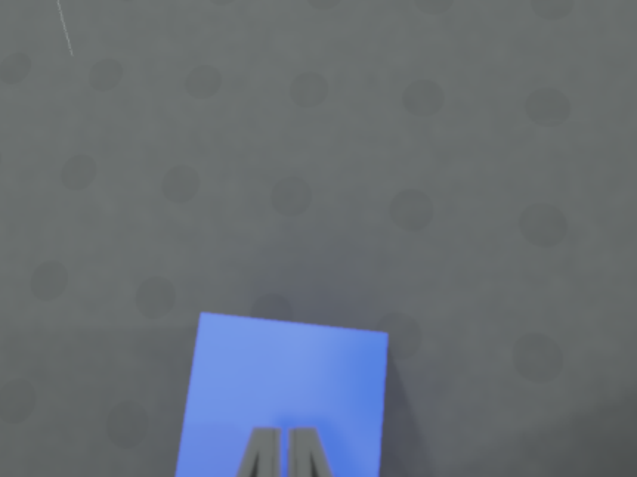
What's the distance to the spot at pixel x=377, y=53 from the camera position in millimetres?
~157 mm
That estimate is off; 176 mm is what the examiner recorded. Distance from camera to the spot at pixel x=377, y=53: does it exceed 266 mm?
No
